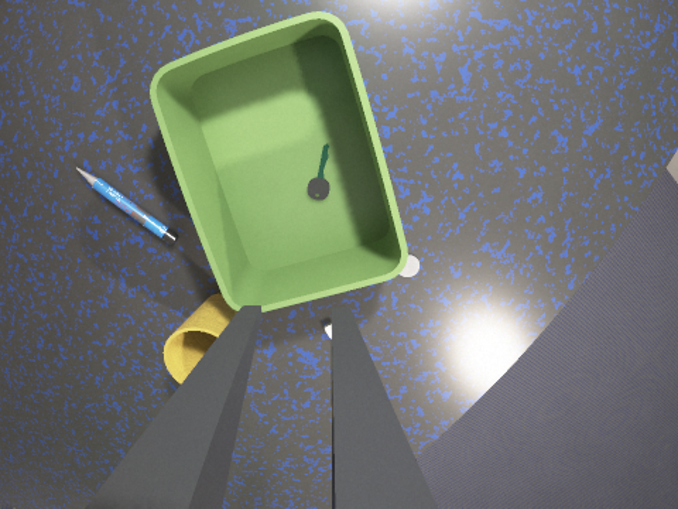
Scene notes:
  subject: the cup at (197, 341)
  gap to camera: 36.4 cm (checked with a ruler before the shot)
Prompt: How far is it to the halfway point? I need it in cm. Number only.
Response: 18.2

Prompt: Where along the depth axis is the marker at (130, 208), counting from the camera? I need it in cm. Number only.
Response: 34.3

